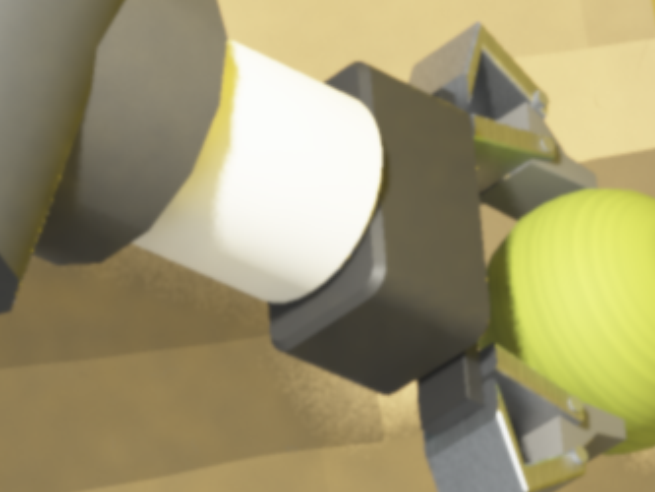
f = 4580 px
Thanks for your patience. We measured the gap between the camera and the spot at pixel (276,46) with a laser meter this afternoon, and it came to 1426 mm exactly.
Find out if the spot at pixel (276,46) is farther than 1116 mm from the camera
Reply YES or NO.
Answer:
YES
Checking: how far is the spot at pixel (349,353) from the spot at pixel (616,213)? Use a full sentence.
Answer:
From the spot at pixel (349,353) to the spot at pixel (616,213) it is 88 mm.
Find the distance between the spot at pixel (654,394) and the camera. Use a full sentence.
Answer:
Measured from the camera, the spot at pixel (654,394) is 1172 mm away.
